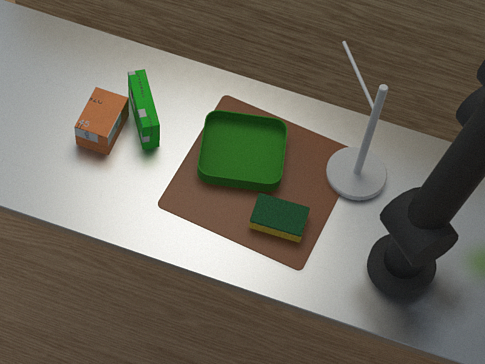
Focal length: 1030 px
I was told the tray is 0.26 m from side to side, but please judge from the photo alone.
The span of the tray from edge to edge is 0.19 m.
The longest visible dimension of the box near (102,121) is 0.13 m.
